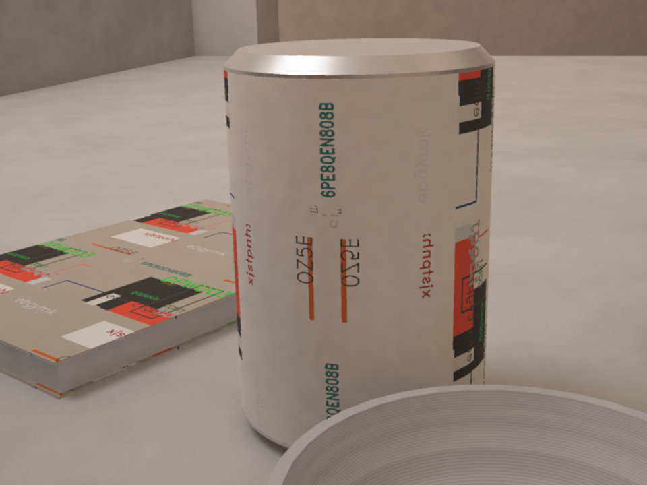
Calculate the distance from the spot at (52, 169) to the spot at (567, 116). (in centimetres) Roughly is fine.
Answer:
47
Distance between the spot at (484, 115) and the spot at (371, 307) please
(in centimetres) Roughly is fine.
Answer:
6
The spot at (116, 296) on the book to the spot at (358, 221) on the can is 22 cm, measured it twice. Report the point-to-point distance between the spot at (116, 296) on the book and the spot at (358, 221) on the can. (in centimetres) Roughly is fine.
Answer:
22
